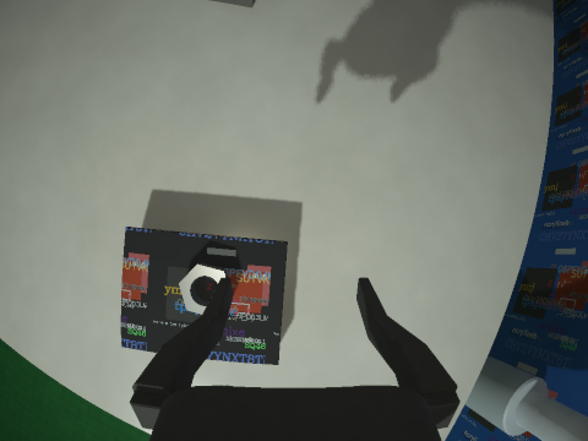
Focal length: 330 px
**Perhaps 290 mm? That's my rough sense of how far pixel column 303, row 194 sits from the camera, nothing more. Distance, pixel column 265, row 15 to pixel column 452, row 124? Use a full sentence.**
As the crow flies, pixel column 265, row 15 to pixel column 452, row 124 is 259 mm.

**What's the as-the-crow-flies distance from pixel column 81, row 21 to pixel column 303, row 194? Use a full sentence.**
The Euclidean distance from pixel column 81, row 21 to pixel column 303, row 194 measures 370 mm.

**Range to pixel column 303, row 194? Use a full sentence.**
The camera depth at pixel column 303, row 194 is 331 mm.

